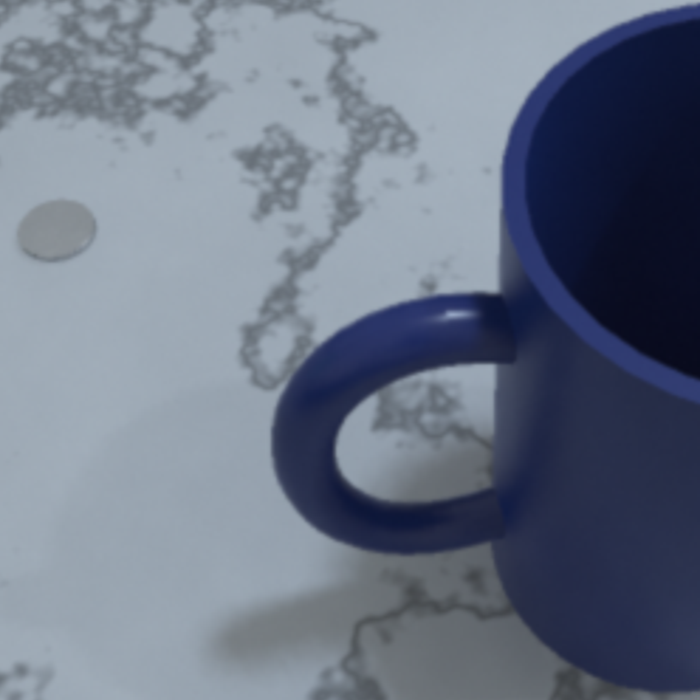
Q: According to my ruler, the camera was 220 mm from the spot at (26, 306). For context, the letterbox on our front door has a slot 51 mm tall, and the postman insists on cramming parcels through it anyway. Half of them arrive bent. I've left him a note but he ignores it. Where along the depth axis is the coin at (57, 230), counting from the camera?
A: 228 mm
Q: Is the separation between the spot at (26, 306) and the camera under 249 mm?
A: yes
